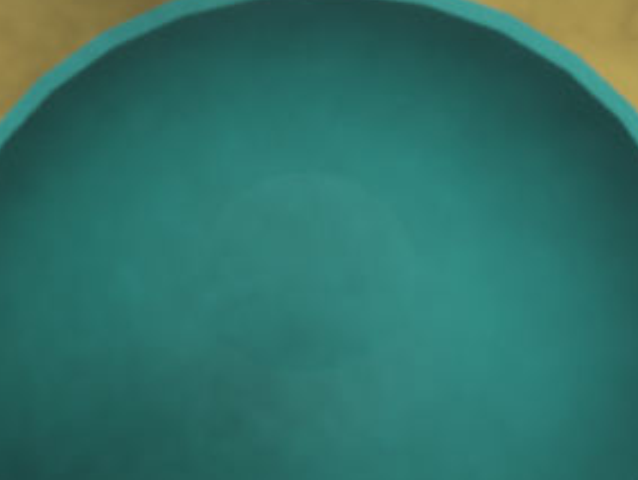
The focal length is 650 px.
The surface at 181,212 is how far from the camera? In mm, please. 193 mm.
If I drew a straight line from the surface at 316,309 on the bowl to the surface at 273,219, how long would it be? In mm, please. 33 mm.
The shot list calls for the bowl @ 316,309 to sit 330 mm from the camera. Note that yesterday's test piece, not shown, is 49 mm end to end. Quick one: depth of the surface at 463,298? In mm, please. 204 mm.
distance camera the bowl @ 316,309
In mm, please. 208 mm.
